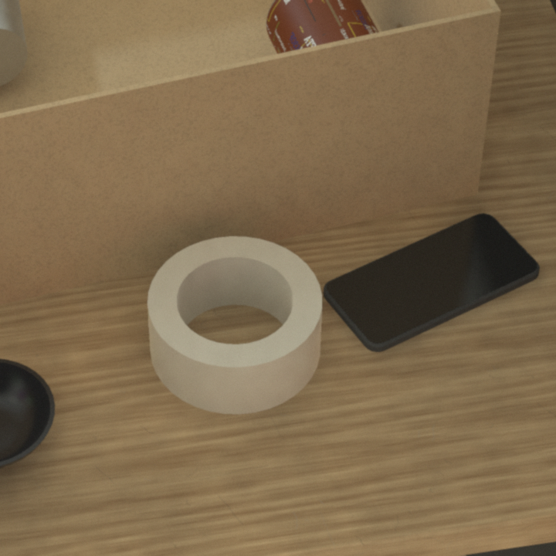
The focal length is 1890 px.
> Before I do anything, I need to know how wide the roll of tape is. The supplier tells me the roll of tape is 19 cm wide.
19 cm.
